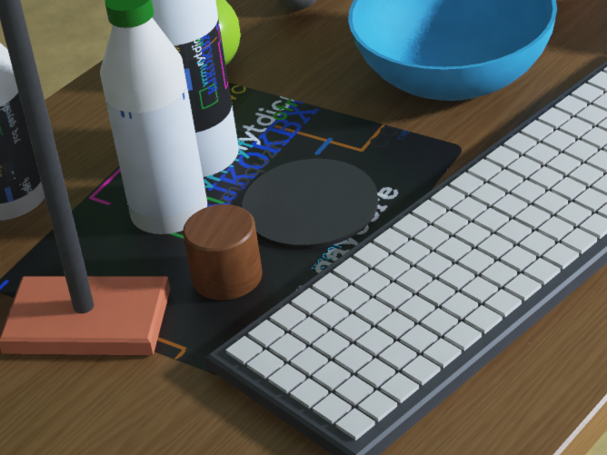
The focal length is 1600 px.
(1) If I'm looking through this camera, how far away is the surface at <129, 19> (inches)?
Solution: Approximately 39.8 inches.
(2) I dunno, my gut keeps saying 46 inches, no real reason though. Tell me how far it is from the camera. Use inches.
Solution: Estimated at 39.8 inches.
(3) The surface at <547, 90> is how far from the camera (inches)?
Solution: 47 inches, roughly.
